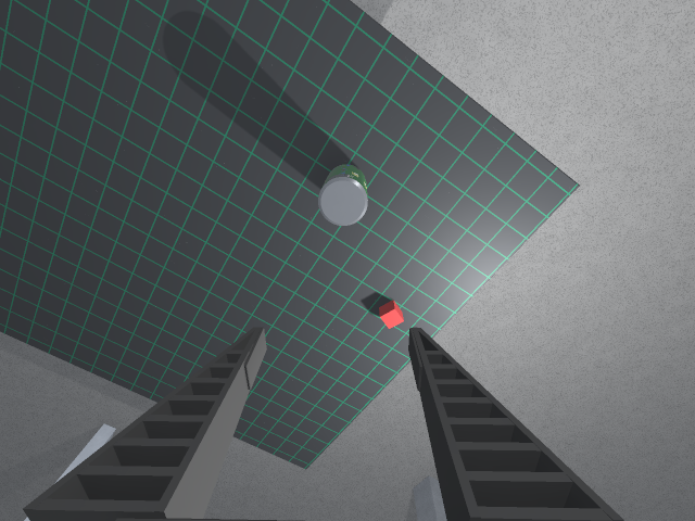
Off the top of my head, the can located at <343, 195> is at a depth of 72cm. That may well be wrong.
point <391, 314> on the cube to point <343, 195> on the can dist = 26.9cm
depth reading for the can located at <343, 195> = 42.6cm
